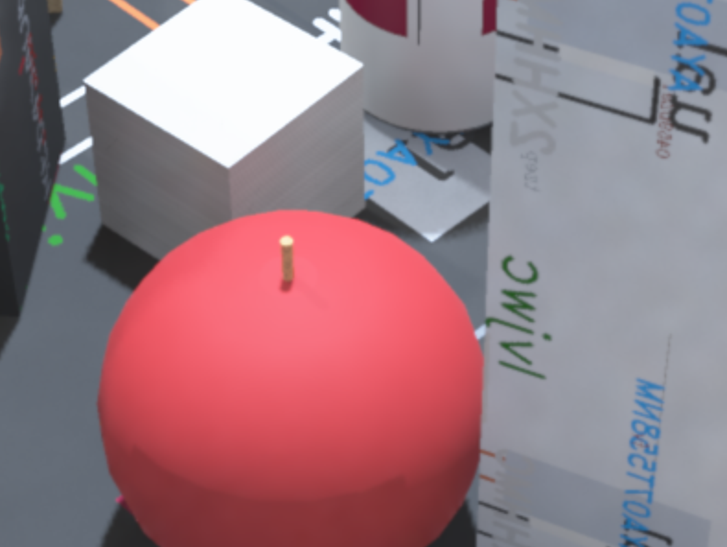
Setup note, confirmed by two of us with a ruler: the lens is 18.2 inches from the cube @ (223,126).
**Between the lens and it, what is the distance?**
18.2 inches

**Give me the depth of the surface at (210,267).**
about 15.8 inches

